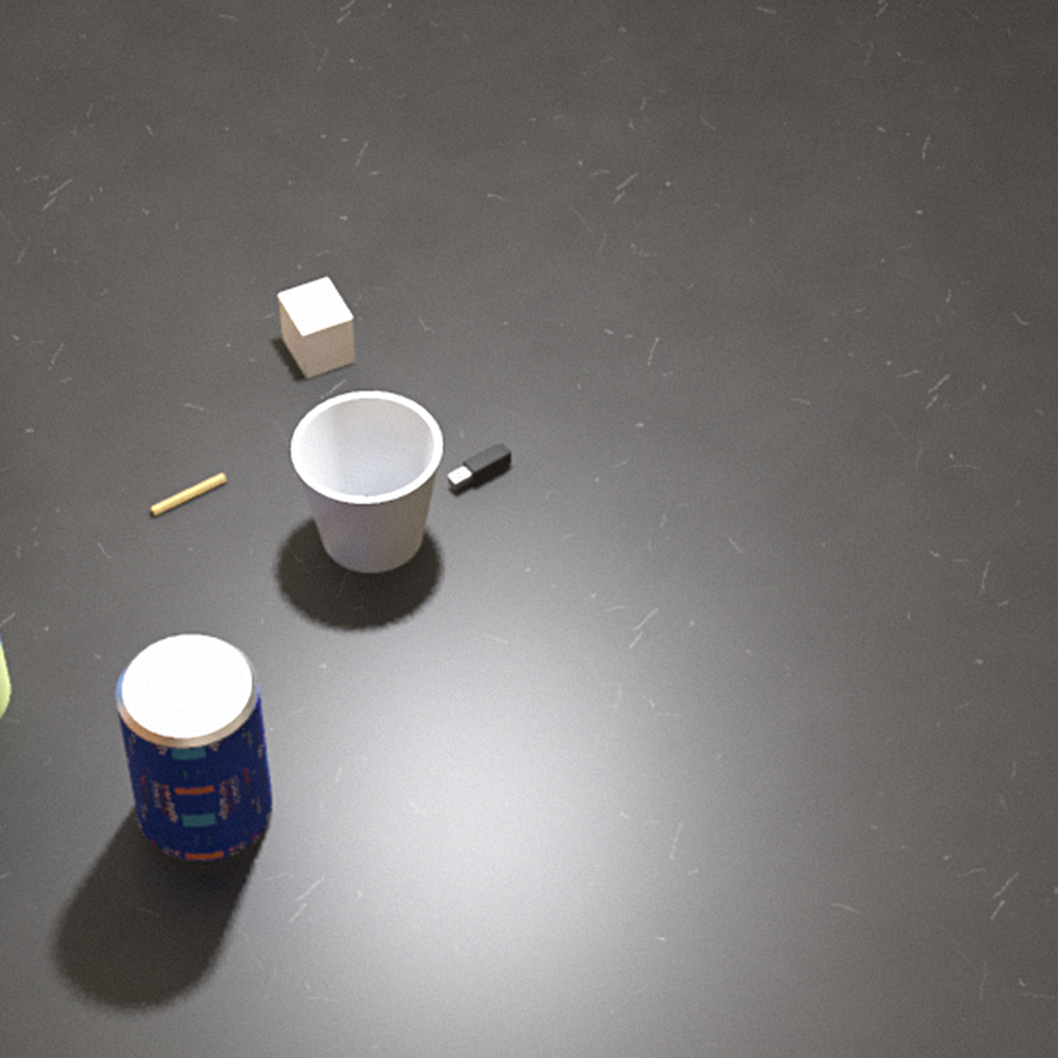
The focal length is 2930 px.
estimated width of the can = 0.07 m.
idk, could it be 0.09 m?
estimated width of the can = 0.07 m.
